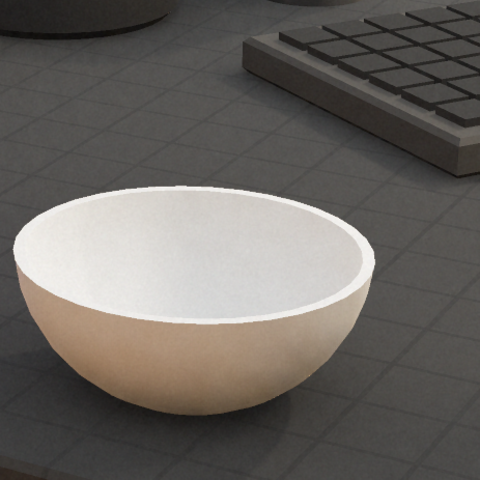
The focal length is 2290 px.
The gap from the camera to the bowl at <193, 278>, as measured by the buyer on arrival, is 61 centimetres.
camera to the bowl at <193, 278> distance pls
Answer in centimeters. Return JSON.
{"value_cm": 61}

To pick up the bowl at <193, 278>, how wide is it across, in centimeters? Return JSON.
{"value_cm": 8.1}

